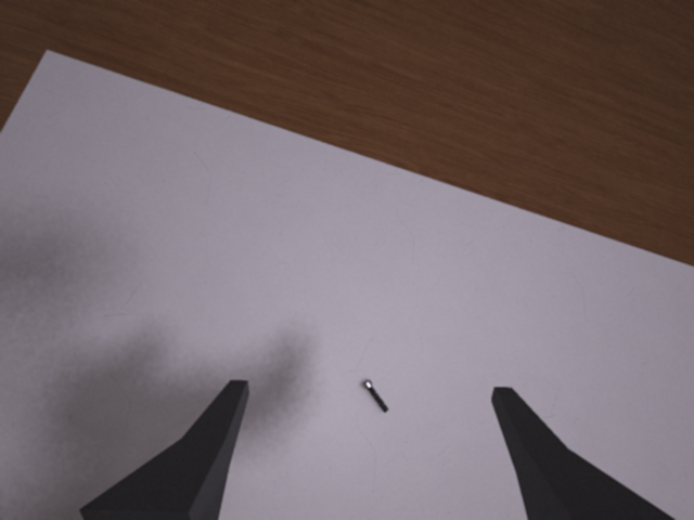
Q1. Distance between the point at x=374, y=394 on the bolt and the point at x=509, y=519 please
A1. 17.5 centimeters

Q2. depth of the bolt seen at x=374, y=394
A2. 37.5 centimeters

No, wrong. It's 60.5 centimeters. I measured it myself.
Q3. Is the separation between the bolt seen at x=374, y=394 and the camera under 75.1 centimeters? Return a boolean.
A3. true

